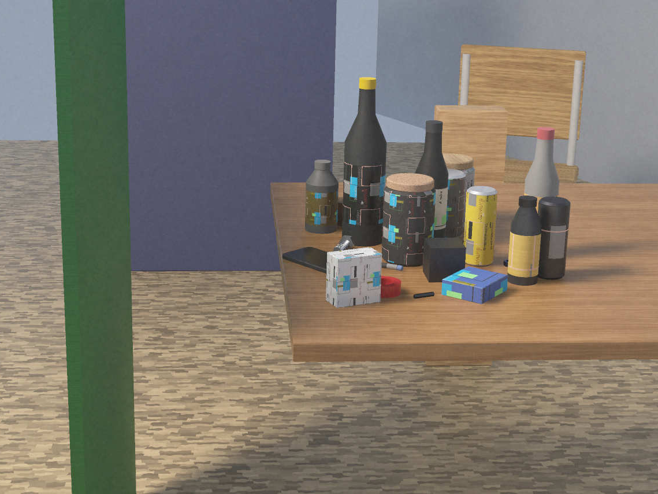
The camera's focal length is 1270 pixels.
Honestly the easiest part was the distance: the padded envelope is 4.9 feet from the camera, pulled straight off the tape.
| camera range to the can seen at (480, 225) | 7.2 feet |
